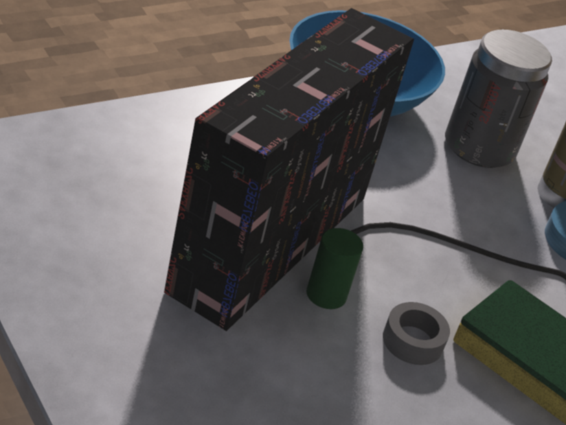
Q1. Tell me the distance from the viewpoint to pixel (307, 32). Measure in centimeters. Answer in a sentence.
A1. The distance from the camera to pixel (307, 32) is 115.2 centimetres.

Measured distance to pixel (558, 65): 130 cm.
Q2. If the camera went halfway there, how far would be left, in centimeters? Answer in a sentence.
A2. It works out to 65 centimetres.

